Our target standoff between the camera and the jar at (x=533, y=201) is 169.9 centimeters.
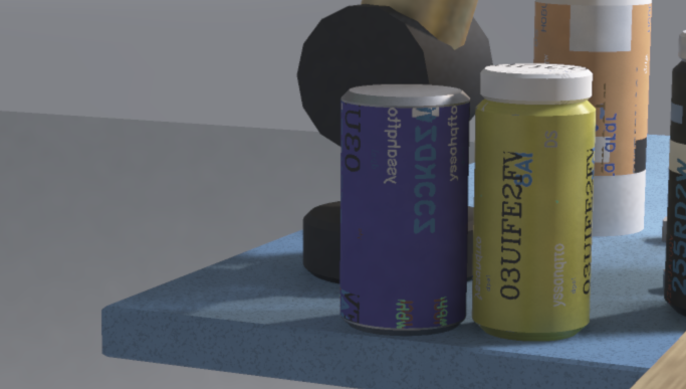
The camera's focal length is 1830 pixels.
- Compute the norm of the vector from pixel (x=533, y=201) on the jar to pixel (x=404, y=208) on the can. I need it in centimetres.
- Approx. 6.5 centimeters.
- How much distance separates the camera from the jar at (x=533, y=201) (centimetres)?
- Approx. 90.3 centimeters.
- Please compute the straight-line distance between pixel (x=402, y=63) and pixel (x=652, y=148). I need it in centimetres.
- Approx. 62.7 centimeters.
